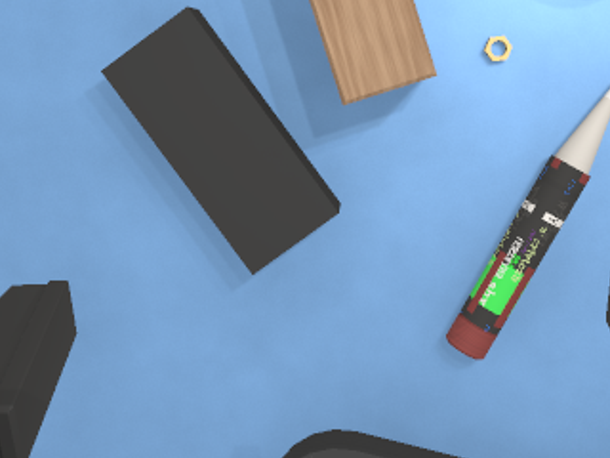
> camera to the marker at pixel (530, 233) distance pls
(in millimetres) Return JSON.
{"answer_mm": 381}
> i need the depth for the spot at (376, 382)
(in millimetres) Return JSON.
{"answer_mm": 414}
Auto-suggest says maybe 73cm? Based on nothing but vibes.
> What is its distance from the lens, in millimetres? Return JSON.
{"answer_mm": 414}
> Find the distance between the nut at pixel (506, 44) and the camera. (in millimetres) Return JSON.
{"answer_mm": 381}
